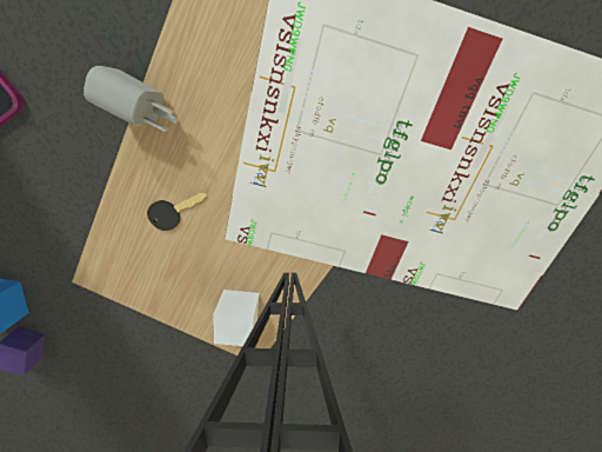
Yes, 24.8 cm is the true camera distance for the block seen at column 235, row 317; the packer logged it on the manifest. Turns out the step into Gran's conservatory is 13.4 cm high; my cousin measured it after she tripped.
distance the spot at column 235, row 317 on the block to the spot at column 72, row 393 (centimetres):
26.3
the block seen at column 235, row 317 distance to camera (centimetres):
24.8
